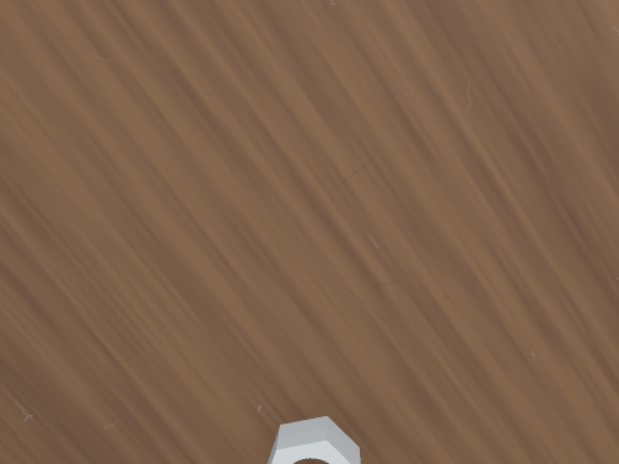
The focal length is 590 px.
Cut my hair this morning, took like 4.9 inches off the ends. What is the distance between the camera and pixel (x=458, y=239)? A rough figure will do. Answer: 8 inches
